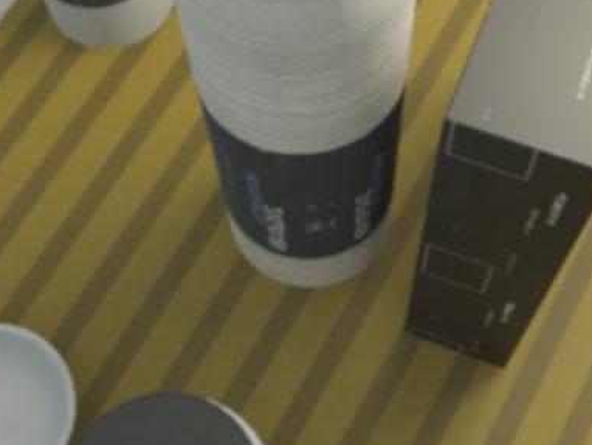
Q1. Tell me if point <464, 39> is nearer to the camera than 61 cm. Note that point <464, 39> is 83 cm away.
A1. no

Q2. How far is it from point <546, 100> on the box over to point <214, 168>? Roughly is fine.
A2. roughly 39 cm

